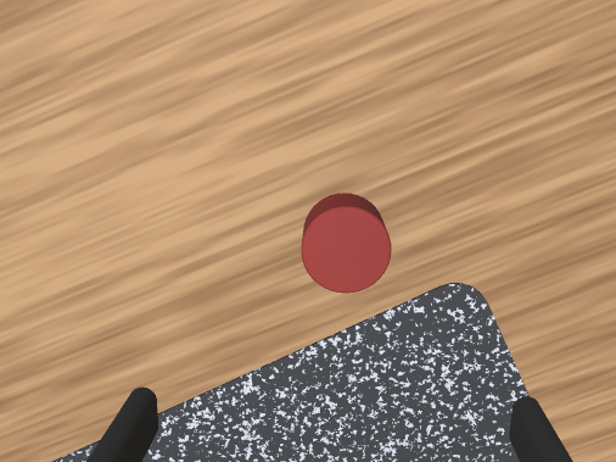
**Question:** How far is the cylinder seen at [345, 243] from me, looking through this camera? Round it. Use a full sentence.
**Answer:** The cylinder seen at [345, 243] sits 7 in from the camera.

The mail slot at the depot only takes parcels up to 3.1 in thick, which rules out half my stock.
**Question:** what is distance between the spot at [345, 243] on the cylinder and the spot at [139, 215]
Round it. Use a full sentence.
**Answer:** In the real scene, the spot at [345, 243] on the cylinder and the spot at [139, 215] are separated by 3 in, point to point.

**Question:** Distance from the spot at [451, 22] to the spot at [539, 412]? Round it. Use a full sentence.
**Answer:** A straight line from the spot at [539, 412] to the spot at [451, 22] would be 5 in long.

